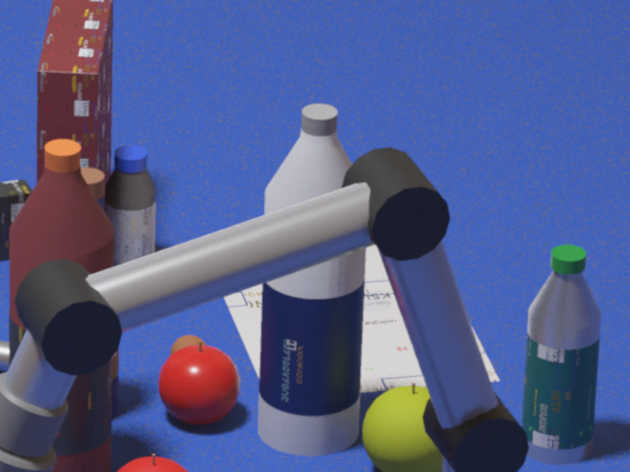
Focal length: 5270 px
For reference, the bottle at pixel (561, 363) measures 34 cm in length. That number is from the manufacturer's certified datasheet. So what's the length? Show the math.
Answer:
Actual size = 34.0 cm (your figure)
There's nothing to calculate: the length is 34.0 cm.
